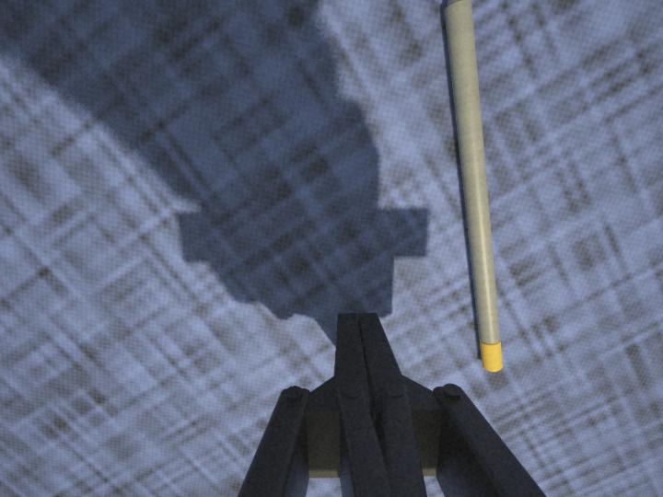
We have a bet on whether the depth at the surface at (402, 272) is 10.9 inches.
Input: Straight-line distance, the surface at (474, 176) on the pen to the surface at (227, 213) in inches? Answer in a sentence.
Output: The surface at (474, 176) on the pen and the surface at (227, 213) are 3.6 inches apart.
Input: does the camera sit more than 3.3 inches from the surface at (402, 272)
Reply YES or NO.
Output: YES
